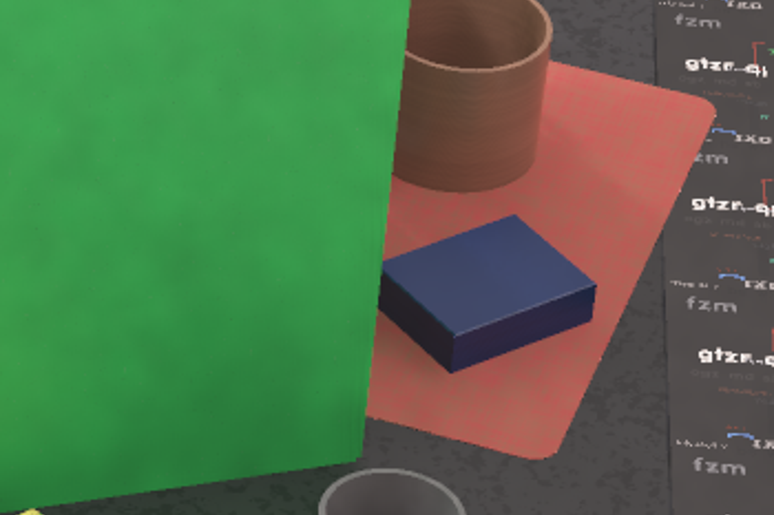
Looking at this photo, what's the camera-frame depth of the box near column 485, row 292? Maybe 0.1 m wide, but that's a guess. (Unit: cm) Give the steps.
Real size ~ 9.2 cm
Opposite edges: (399, 324), (567, 261)
Apparent size = sqrt((567 - 399)**2 + (324 - 261)**2) = 179 px
Focal length ~ 4630 px
Distance = focal length * real size / apparent size = 4630 * 9.2 / 179 = 238.0 cm
